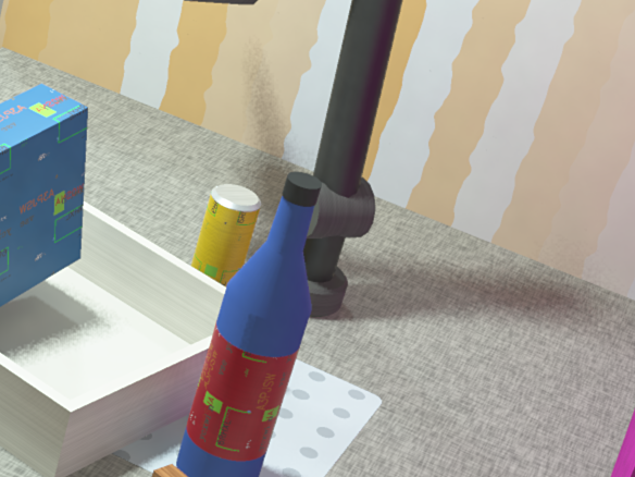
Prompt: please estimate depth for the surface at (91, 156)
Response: About 208 cm.

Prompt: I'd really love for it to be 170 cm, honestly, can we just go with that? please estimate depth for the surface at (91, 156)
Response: About 208 cm.

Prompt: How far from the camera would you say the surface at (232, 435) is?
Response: About 151 cm.

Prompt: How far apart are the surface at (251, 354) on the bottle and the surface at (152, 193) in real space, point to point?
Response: About 60 cm.

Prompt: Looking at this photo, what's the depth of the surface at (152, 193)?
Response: About 204 cm.

